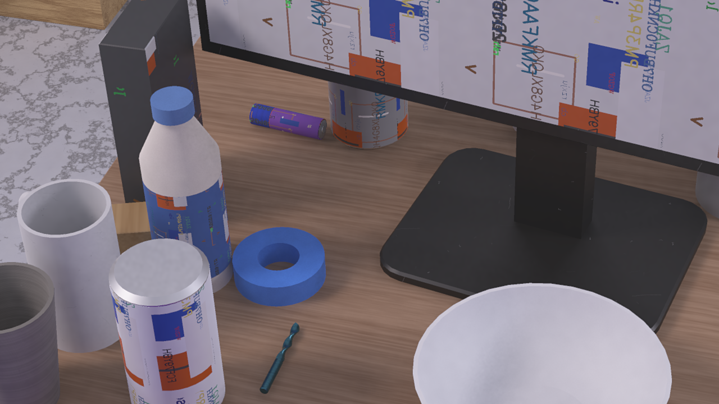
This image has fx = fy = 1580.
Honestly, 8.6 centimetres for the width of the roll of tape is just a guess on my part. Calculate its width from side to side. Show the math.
Distance: about 118.7 cm
Endpoints: (233, 266), (324, 266)
Size in the image = 324 - 233 = 91 px
True size = distance * size in the image / focal length = 118.7 * 91 / 1580 = 6.8 cm
